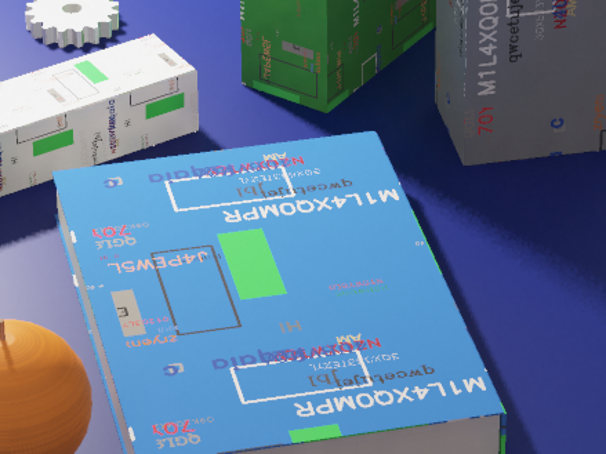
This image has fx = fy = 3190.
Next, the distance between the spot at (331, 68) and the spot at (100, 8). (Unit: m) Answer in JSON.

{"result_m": 0.16}

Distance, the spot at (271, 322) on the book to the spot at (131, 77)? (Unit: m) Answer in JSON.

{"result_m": 0.22}

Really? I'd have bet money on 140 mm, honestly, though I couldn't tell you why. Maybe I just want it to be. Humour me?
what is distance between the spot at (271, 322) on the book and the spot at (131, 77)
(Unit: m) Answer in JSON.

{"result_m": 0.22}

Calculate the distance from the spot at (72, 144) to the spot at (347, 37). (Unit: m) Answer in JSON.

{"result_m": 0.16}

